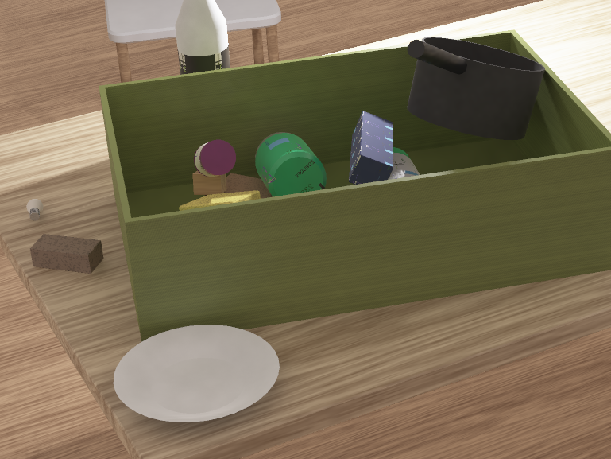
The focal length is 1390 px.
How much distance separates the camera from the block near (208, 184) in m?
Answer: about 1.92 metres
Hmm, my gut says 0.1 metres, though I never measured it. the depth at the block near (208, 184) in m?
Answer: about 1.92 metres
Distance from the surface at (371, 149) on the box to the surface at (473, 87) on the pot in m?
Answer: about 0.16 metres
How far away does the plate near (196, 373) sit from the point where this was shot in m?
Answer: about 1.61 metres
